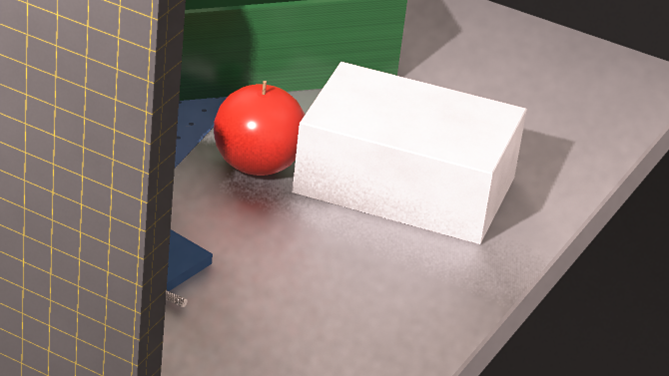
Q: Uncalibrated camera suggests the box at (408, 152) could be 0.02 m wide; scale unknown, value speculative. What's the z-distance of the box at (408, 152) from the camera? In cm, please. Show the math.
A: True size ≈ 10.2 cm
Edges: (389, 218), (424, 83)
Apparent size = √((424 - 389)² + (218 - 83)²) = 139 px
Focal length ≈ 2200 px
Depth = focal length · true size / apparent size = 2200 · 10.2 / 139 = 161.4 cm
